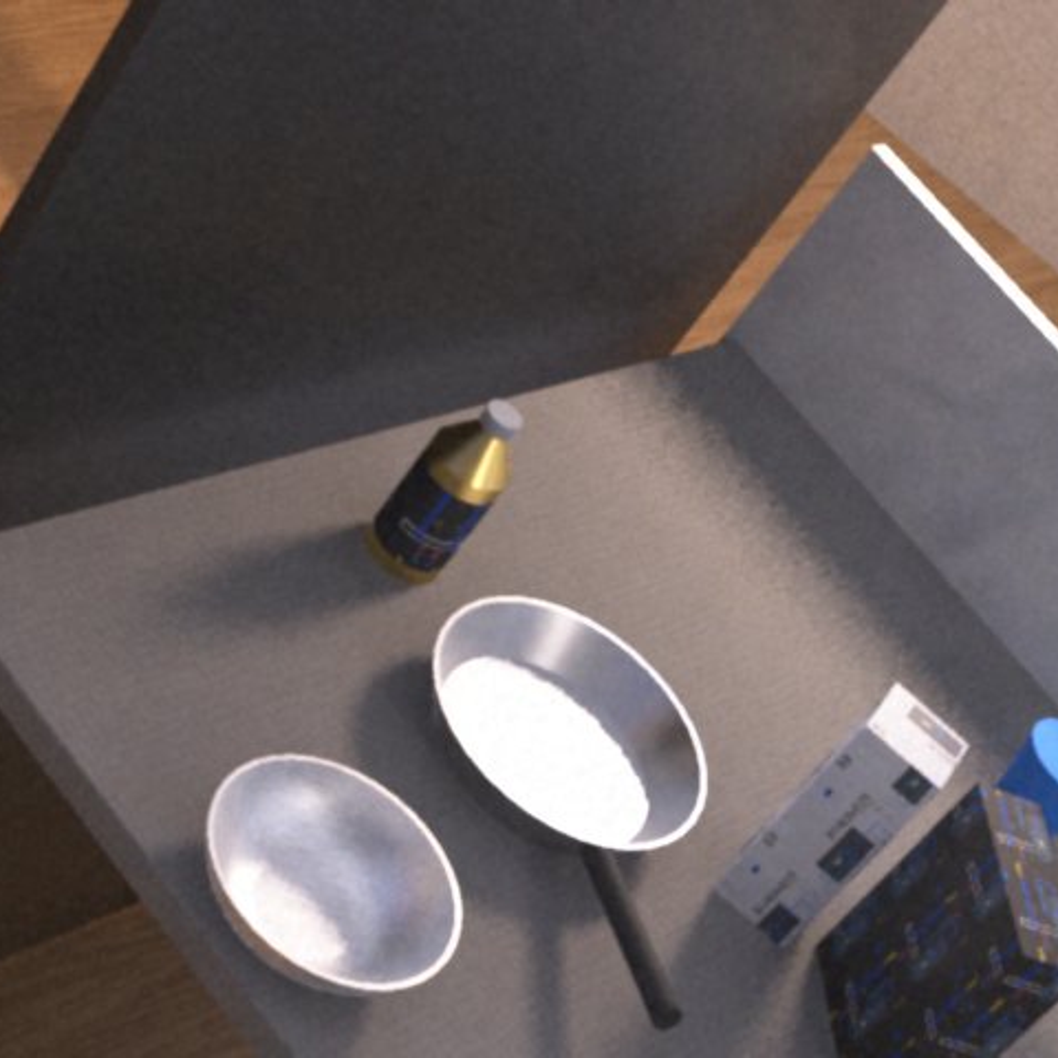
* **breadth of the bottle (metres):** 0.07
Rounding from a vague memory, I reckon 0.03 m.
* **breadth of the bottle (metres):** 0.07
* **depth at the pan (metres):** 2.24
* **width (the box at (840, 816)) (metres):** 0.07
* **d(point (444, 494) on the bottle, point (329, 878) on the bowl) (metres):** 0.35
